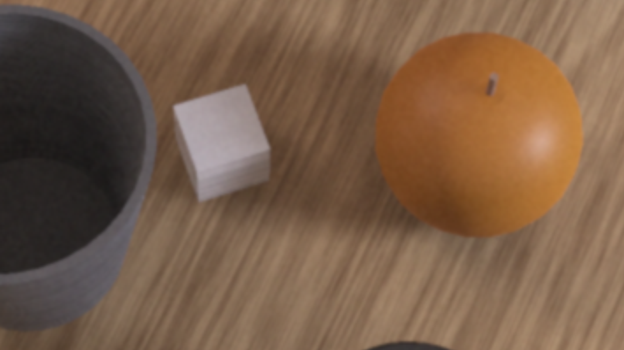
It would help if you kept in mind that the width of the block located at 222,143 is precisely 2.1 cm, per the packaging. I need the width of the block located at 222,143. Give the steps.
Real size = 2.1 cm (from the question)
Answer: 2.1 cm
